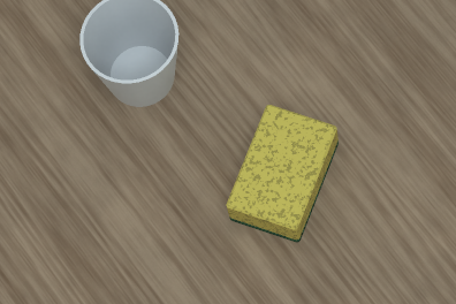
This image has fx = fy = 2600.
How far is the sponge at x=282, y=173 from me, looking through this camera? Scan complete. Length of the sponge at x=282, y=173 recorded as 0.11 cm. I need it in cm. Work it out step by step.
0.11 cm can't be right, so I'll go by the picture.
Real size ≈ 10.5 cm
Endpoints: (260, 229), (305, 117)
Size in pixels = √((305 - 260)² + (229 - 117)²) = 121 px
Distance = focal length × real size / size in pixels = 2600 × 10.5 / 121 = 225.6 cm
